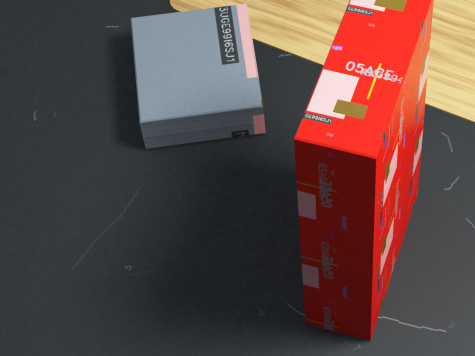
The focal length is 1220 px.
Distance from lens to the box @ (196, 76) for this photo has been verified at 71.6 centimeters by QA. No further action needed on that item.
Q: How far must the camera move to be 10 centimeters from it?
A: 61.6 centimeters.
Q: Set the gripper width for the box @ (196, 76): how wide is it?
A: 7.1 centimeters.
